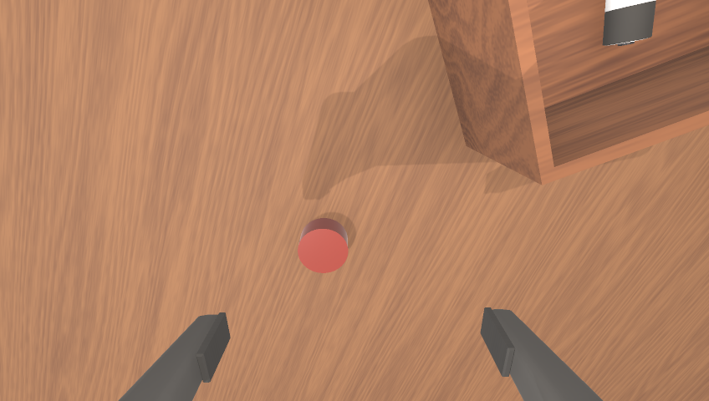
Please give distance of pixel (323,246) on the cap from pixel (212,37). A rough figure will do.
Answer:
I get 5 in.
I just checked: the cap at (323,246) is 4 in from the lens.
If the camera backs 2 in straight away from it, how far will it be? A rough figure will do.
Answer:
It works out to 6 in.
